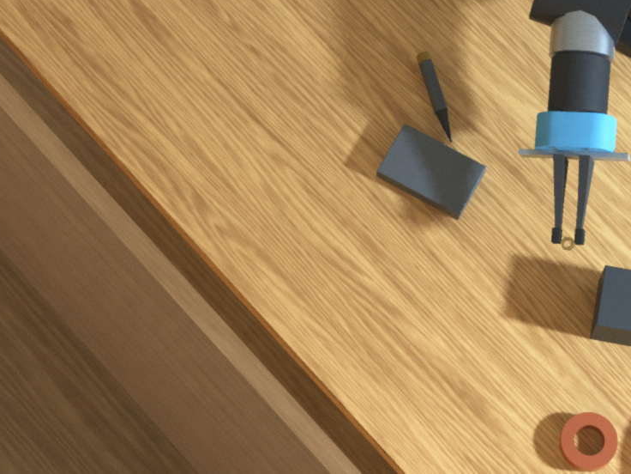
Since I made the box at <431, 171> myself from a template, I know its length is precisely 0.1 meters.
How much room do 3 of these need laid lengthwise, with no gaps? 0.3 meters
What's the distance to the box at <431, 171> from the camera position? 2.25 meters
